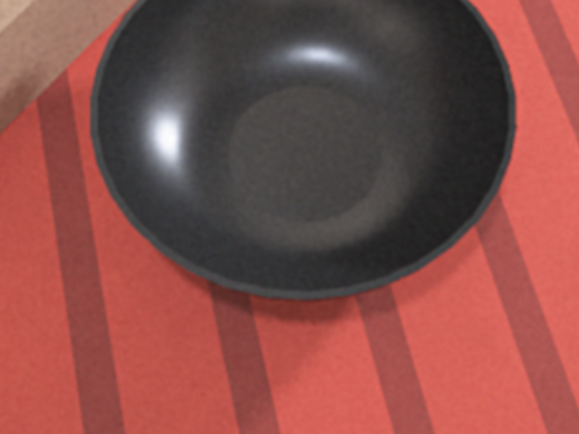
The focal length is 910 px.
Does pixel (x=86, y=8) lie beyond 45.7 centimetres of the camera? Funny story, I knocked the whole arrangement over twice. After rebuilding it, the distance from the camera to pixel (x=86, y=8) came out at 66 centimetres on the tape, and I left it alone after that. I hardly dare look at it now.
yes

